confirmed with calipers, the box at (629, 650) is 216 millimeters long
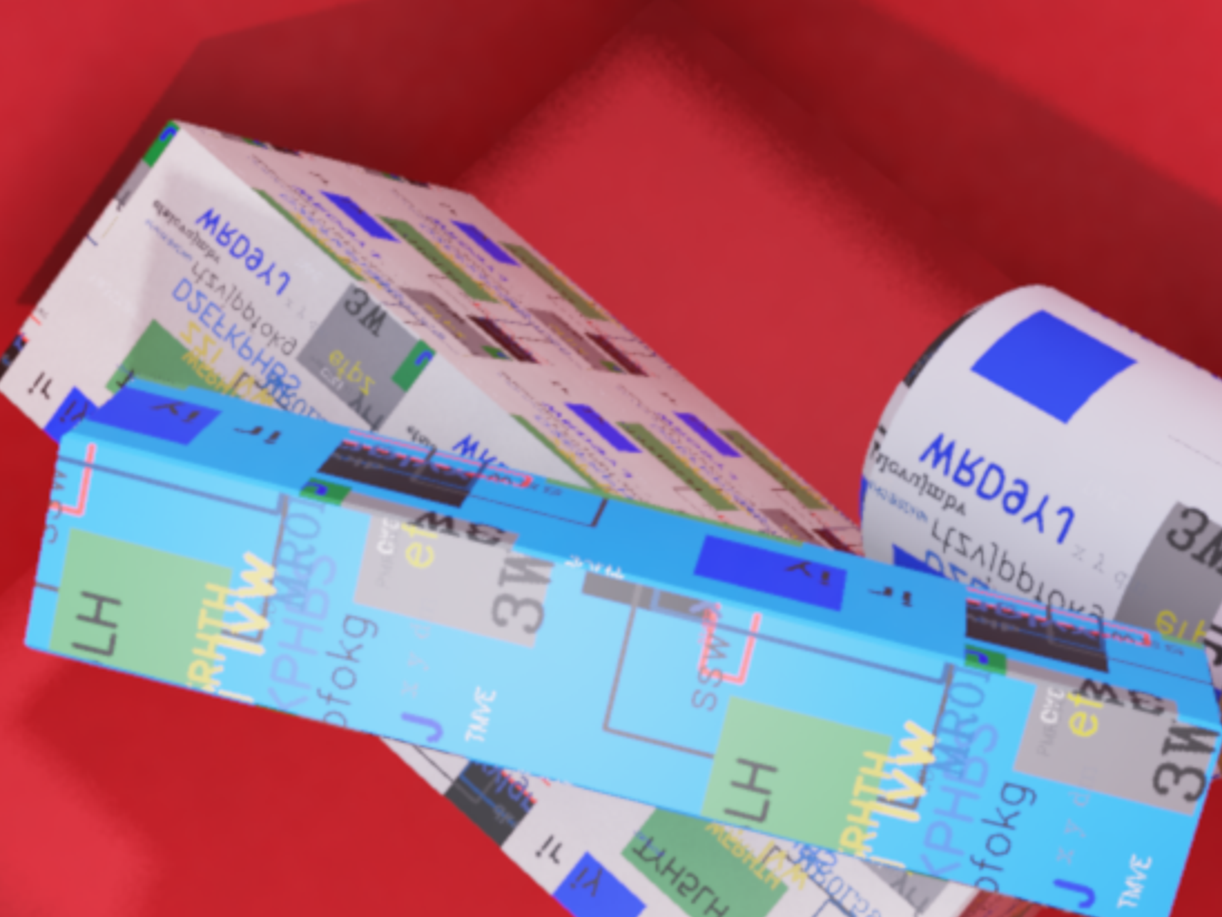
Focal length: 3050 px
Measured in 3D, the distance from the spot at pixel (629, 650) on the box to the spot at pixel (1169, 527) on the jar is 149 millimeters.
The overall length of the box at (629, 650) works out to 216 millimeters.
